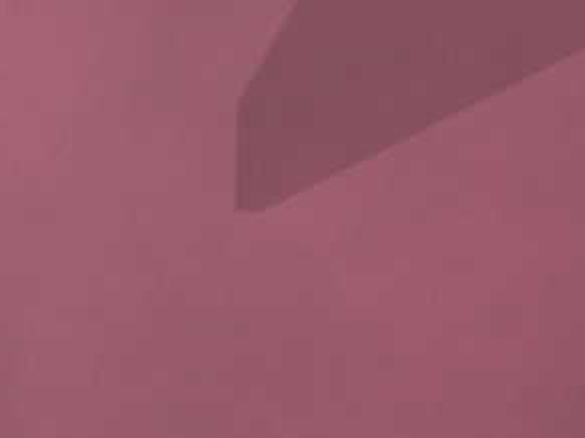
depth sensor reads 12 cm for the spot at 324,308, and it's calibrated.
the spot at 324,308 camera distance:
12 cm
